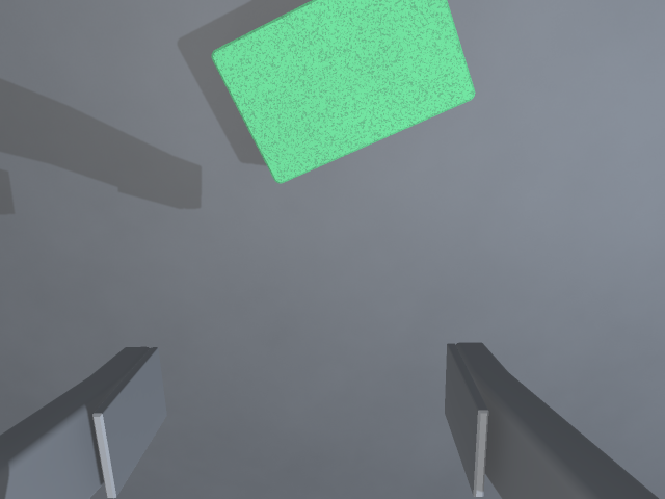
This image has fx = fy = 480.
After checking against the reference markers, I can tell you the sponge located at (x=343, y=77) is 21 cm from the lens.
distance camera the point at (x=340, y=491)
Roughly 36 cm
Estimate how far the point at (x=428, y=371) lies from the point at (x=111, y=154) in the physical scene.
Roughly 23 cm
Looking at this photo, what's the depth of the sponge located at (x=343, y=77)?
21 cm
